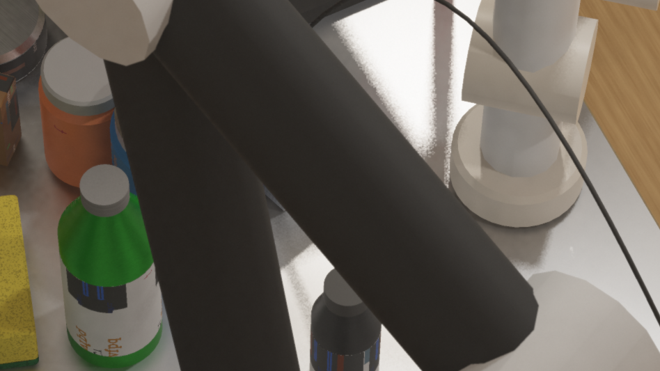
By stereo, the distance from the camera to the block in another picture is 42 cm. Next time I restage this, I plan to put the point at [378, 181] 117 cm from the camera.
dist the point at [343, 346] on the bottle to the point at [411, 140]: 23 cm.
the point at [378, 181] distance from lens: 149 cm.
